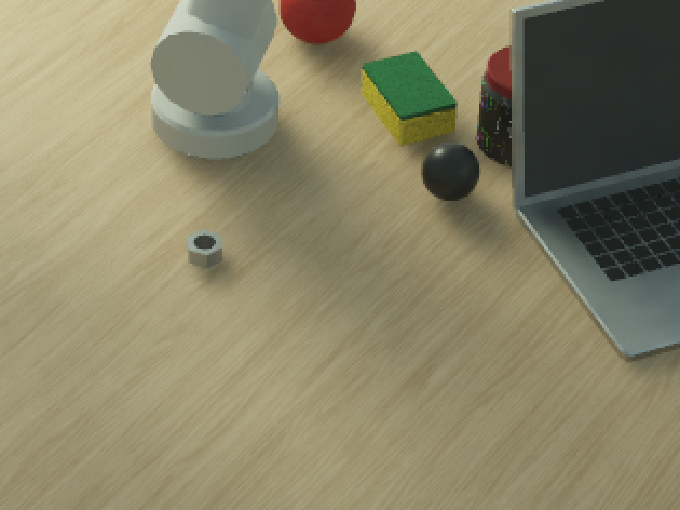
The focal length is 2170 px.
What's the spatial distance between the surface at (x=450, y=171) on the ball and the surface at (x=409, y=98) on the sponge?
About 0.4 feet.
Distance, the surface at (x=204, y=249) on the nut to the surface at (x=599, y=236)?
About 1.2 feet.
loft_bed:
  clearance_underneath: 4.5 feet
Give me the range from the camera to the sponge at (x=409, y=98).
About 7.2 feet.
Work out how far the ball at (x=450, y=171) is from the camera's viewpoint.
About 6.8 feet.
